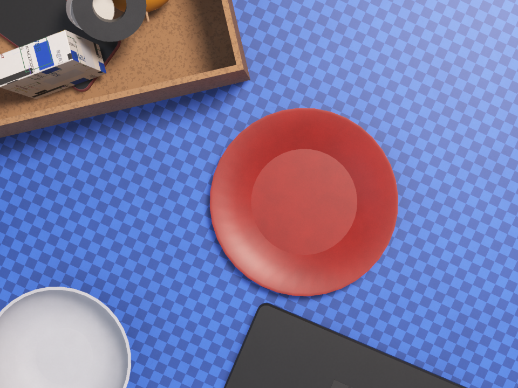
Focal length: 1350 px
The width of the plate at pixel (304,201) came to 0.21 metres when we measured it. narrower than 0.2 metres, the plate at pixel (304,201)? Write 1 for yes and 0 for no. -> 0
